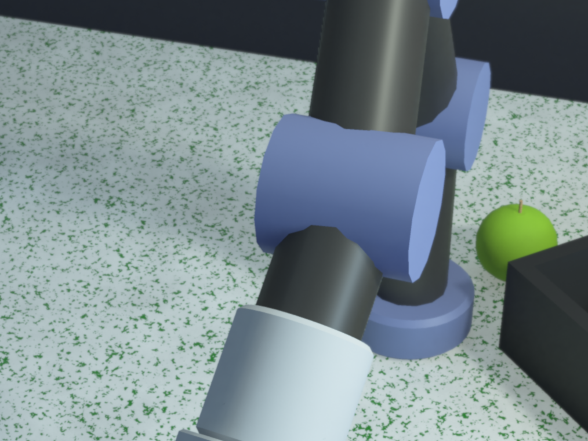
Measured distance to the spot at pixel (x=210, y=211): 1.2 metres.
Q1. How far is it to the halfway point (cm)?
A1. 60 cm.

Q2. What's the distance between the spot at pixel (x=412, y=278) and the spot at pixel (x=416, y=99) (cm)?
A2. 9.3 cm.

